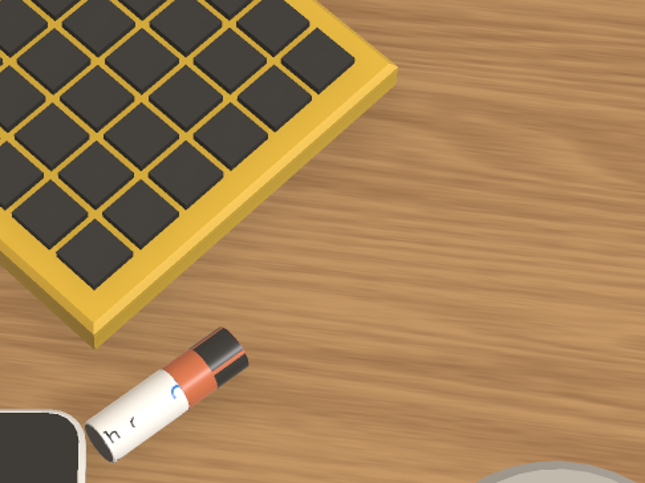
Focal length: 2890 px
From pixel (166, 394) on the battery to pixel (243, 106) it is 0.099 m.
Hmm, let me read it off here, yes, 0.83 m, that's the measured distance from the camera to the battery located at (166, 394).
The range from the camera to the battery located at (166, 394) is 0.83 m.
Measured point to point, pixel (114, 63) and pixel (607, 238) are 0.158 m apart.
